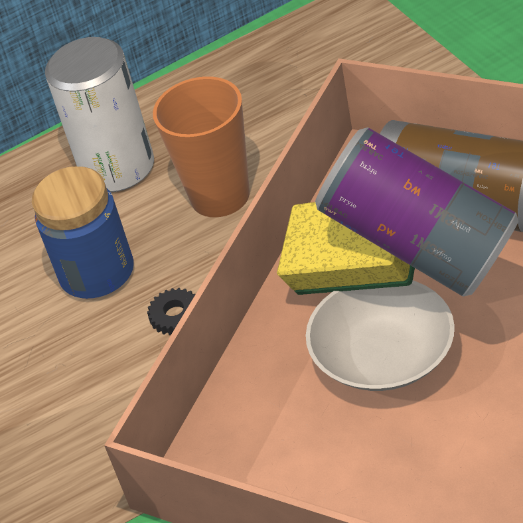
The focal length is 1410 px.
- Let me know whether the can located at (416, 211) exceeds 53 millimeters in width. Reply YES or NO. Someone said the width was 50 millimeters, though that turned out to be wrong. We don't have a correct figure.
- YES
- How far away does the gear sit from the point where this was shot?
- 1091 millimeters.
